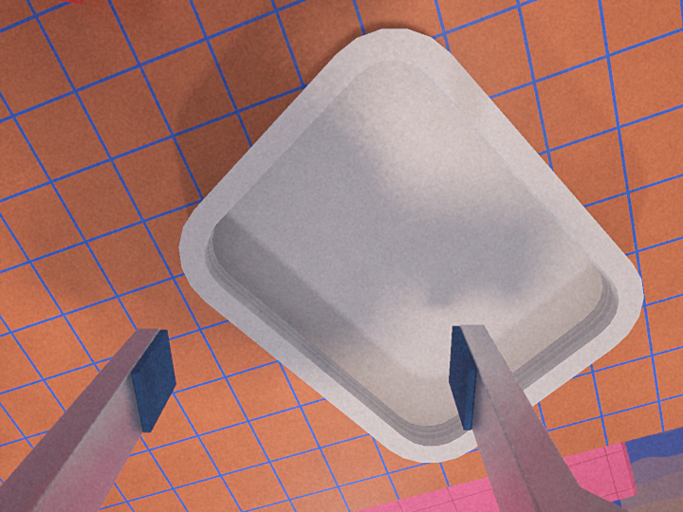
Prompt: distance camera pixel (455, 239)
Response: approx. 0.142 m

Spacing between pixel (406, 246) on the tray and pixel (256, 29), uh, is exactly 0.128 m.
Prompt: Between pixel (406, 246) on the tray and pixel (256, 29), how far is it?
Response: 0.128 m

